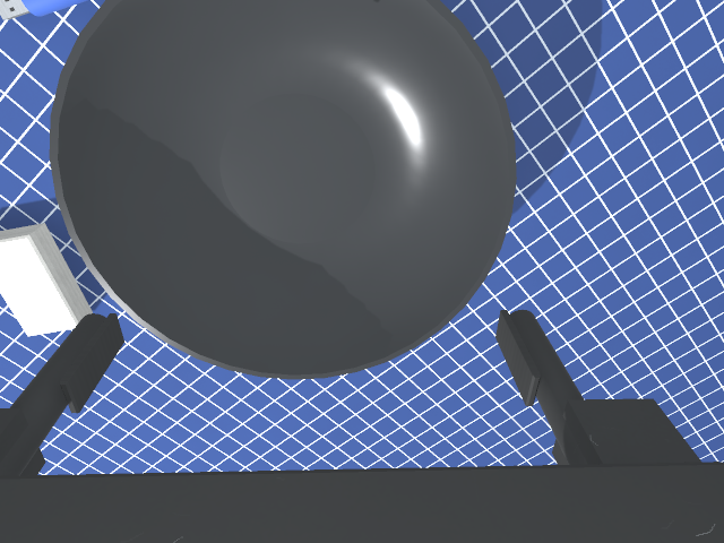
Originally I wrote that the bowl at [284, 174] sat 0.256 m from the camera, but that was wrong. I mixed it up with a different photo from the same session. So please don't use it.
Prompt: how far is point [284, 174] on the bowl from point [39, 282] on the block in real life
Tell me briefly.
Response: roughly 0.135 m

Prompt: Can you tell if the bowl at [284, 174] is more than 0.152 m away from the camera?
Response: yep

